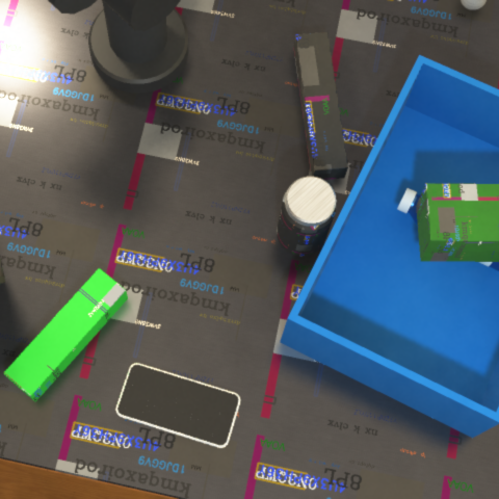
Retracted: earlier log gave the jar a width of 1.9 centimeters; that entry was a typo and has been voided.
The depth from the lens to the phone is 121.9 centimeters.
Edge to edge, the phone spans 6.7 centimeters.
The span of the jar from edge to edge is 6 centimeters.
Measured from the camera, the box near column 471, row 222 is 115.8 centimeters away.
